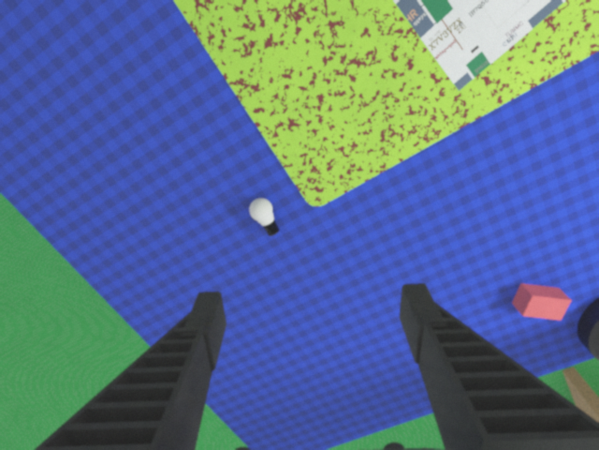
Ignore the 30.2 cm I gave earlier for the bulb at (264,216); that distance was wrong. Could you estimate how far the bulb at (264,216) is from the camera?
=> 31.7 cm
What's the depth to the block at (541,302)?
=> 34.5 cm
